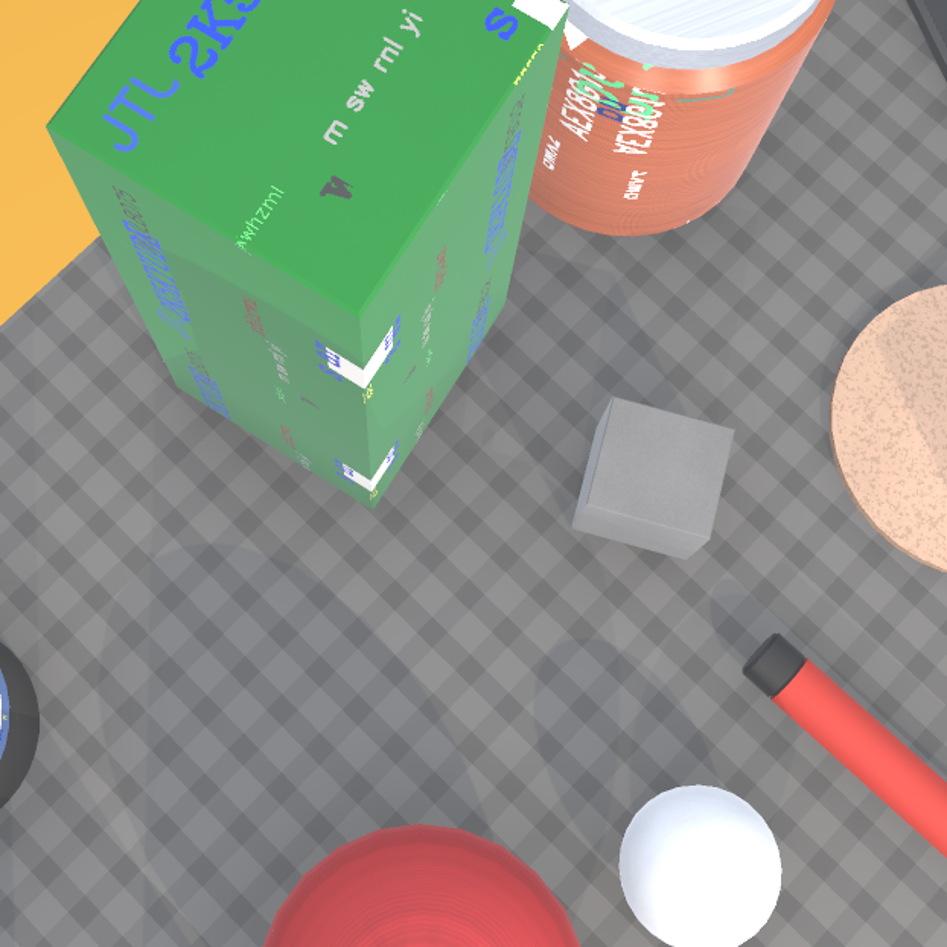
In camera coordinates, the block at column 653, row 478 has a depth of 46.6 centimetres.
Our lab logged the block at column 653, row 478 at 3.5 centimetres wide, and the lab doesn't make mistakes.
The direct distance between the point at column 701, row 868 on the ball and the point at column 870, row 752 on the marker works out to 6.3 centimetres.
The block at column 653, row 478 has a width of 3.5 centimetres.
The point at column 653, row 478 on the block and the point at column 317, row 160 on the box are 17.8 centimetres apart.
